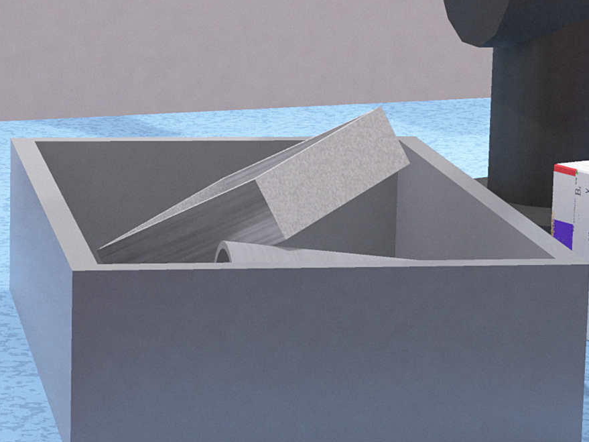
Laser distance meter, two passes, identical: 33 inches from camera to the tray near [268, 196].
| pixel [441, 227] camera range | 37.8 inches |
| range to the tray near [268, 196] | 33 inches |
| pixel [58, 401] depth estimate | 32.5 inches |
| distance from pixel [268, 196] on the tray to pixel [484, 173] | 18.6 inches |
